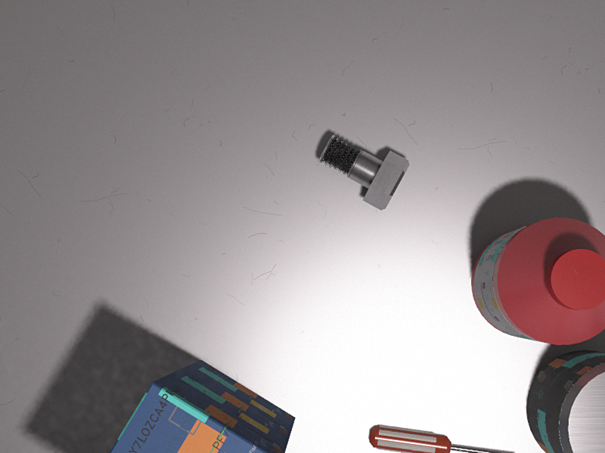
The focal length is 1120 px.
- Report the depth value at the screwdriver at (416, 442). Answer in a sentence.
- In camera coordinates, the screwdriver at (416, 442) has a depth of 69.2 centimetres.
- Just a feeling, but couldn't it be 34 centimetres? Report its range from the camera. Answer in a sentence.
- The z-distance from the camera to the screwdriver at (416, 442) is 69.2 centimetres.
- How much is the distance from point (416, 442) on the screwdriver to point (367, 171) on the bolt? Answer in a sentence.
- Between point (416, 442) on the screwdriver and point (367, 171) on the bolt, the distance is 17.1 centimetres.
